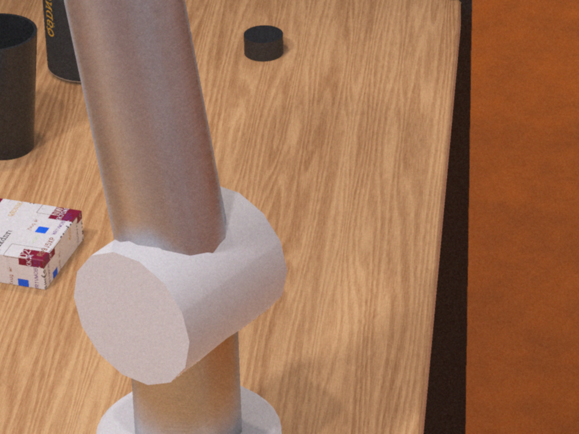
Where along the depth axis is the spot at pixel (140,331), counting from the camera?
It's about 173 cm away.

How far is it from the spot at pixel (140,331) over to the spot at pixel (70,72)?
My estimate is 65 cm.

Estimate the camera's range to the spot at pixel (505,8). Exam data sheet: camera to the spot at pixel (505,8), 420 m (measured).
That 420 m doesn't fit this picture. I'd estimate 420 cm.

